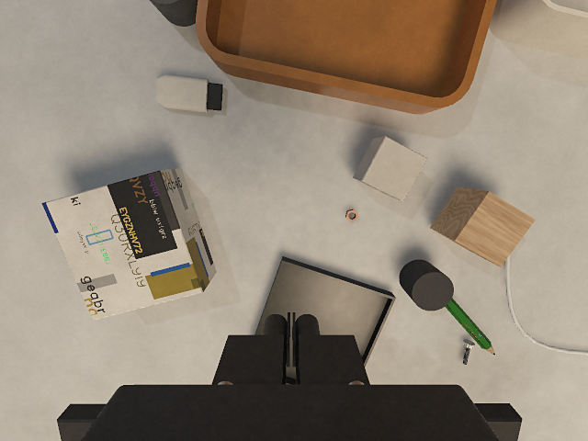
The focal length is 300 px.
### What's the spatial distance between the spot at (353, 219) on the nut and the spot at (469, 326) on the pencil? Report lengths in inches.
6 inches

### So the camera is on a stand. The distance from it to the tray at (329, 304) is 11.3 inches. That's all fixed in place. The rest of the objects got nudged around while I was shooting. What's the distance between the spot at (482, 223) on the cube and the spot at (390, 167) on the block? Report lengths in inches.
3.2 inches

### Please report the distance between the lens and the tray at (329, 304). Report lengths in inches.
11.3 inches

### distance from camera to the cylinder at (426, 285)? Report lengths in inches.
9.9 inches

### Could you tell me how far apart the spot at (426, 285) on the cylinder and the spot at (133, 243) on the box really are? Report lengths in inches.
9.3 inches

